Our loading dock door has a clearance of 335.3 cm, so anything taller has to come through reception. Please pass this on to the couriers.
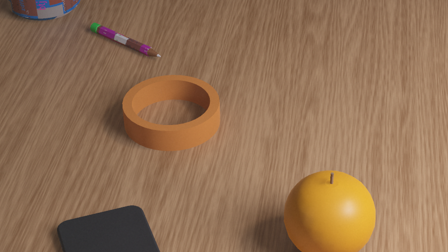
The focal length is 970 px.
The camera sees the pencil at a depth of 106.6 cm.
